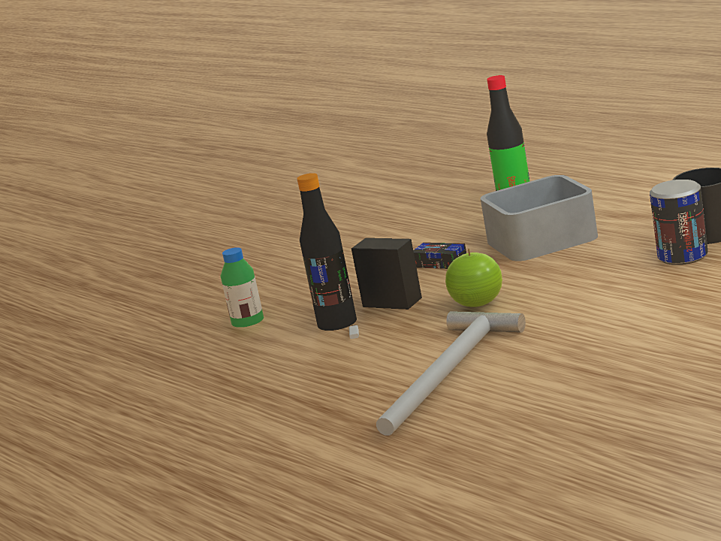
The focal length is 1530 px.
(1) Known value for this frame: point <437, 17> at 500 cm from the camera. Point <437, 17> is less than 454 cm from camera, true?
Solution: No
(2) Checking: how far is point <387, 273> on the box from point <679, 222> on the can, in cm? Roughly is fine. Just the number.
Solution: 51
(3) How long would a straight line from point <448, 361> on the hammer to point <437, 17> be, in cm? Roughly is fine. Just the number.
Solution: 280
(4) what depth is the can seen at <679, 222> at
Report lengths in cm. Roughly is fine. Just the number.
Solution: 260
